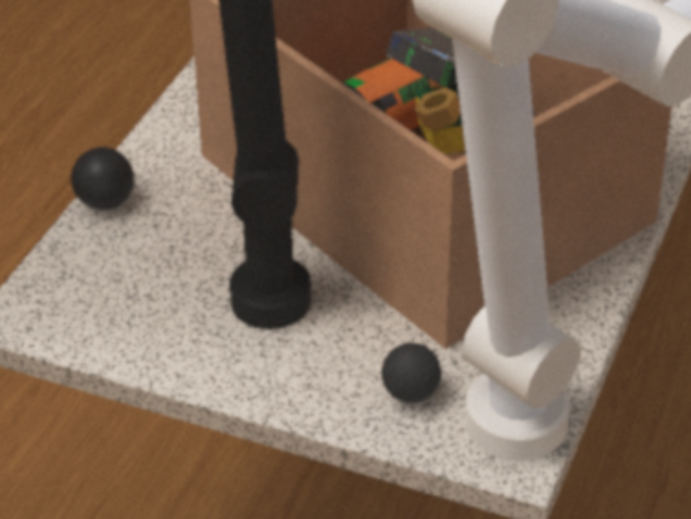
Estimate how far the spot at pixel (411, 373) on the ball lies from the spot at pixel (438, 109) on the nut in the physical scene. About 0.27 m
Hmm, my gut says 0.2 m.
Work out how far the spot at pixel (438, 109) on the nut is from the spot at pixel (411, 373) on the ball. About 0.27 m
